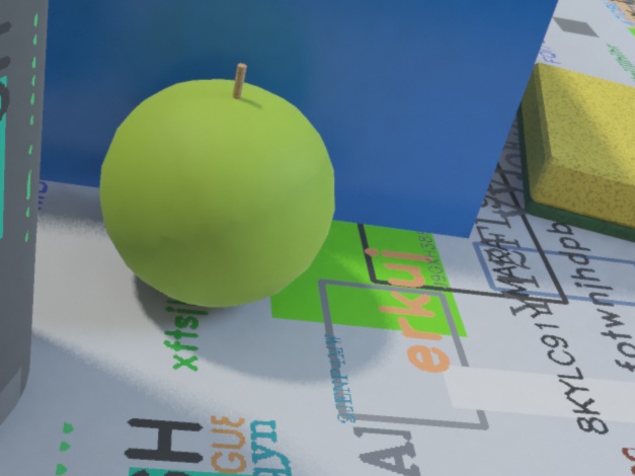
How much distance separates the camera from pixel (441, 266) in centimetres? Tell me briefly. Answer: It's about 33.5 cm away.
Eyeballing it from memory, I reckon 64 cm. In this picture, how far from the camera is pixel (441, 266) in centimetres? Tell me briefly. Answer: It's about 33.5 cm away.
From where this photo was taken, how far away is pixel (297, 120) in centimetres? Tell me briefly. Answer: Roughly 26.9 cm.
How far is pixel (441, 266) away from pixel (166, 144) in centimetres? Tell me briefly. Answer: About 12.7 cm apart.
